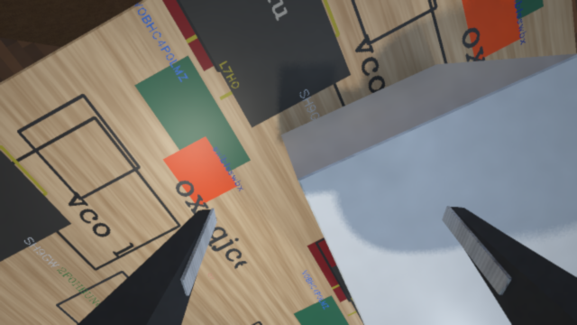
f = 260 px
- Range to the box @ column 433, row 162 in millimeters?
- 118 millimetres
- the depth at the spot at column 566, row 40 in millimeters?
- 205 millimetres
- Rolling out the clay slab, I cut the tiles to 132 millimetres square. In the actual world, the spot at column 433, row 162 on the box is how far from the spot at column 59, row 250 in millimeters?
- 288 millimetres
